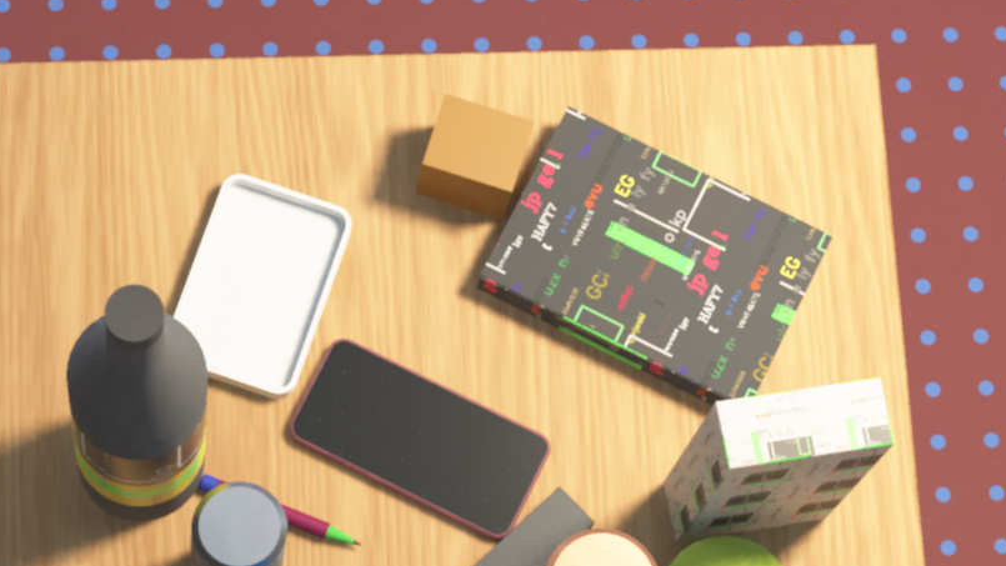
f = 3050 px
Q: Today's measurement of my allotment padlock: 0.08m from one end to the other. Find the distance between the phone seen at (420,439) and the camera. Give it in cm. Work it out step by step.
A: True span ~ 14.6 cm
Endpoints: (310, 384), (529, 493)
Span in the image = sqrt((529 - 310)**2 + (493 - 384)**2) = 245 px
Distance = focal length * true span / span in the image = 3050 * 14.6 / 245 = 181.8 cm
